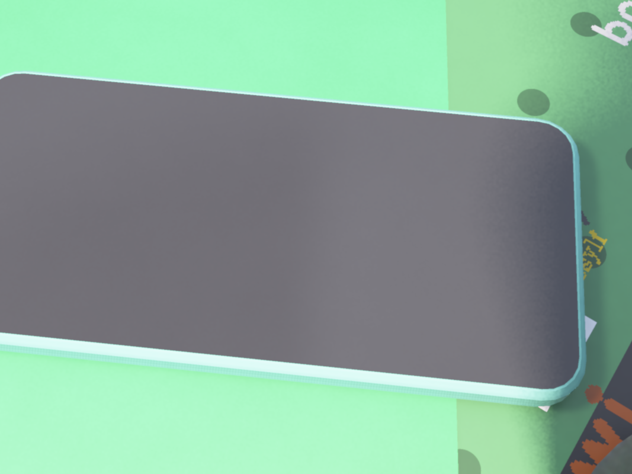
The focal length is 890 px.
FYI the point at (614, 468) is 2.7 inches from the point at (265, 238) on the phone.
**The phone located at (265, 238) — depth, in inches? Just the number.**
6.3

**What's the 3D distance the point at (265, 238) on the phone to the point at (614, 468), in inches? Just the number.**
2.7

